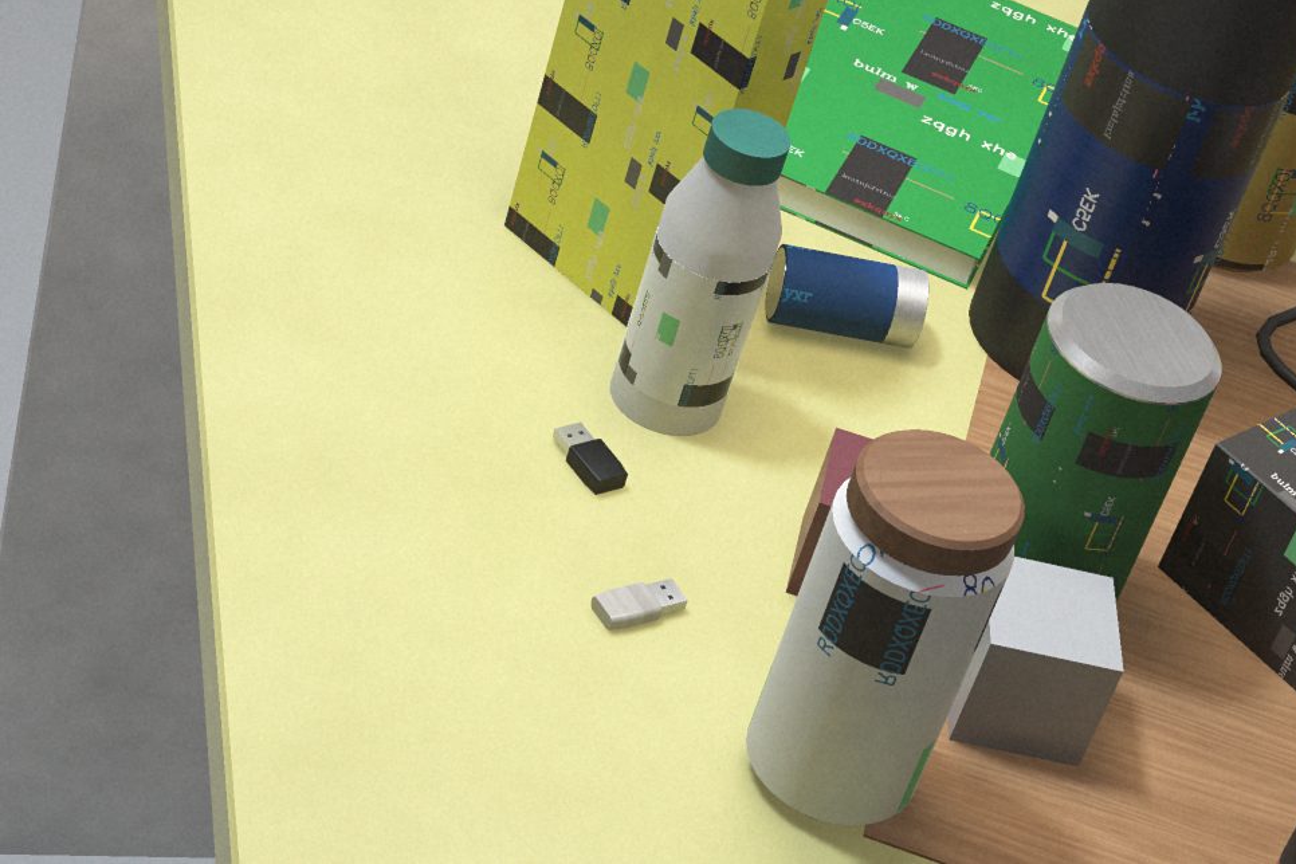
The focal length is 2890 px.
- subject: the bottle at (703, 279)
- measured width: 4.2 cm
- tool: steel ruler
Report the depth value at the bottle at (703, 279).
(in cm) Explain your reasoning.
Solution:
Real span = 4.2 cm (from the question)
Edge pixels: (649, 253), (763, 291)
Span in pixels = √((763 - 649)² + (291 - 253)²) = 120 px
Distance = focal length × real span / span in pixels = 2890 × 4.2 / 120 = 101.2 cm
